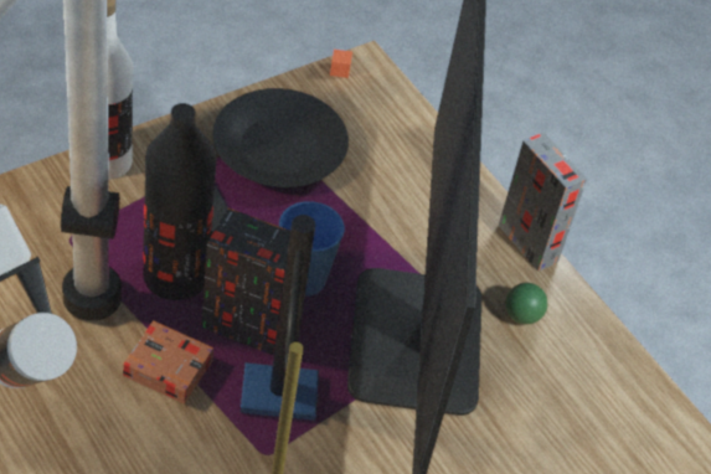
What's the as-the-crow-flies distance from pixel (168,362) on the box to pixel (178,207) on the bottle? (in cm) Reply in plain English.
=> 20 cm or so.
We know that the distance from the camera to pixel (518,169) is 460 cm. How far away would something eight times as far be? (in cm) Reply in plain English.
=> That comes to 3680 cm.
